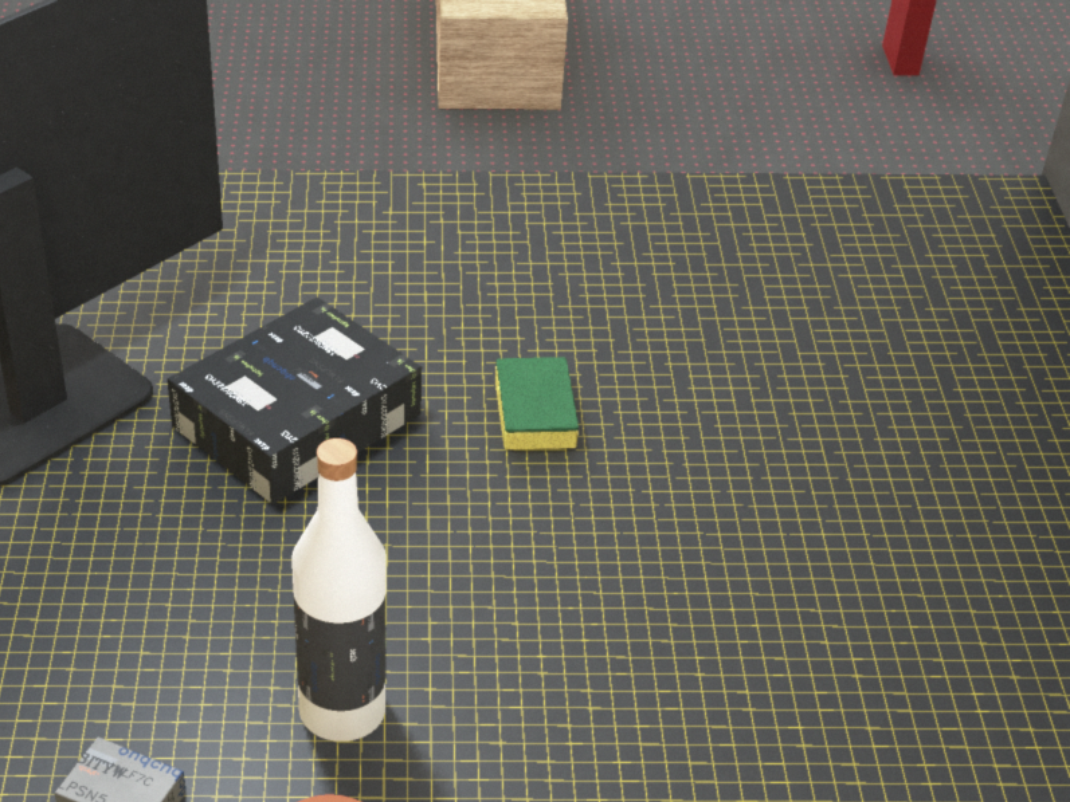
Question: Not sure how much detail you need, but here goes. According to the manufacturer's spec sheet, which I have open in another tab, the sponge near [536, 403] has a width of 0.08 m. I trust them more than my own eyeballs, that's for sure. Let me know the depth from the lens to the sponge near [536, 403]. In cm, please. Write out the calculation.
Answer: Physical size = 8.0 cm, as given
Opposite edges: (499, 404), (574, 402)
Size in the image = √((574 − 499)² + (404 − 402)²) = 75 px
Focal length ≈ 1810 px
Depth = focal length × physical size ÷ size in the image = 1810 × 8.0 ÷ 75 = 193.1 cm
